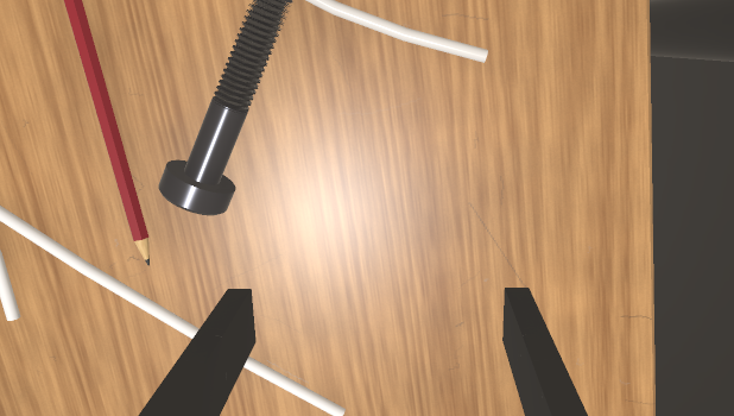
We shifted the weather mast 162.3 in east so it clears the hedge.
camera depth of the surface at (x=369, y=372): 12 in
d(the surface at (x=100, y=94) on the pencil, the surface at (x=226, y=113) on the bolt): 2.4 in
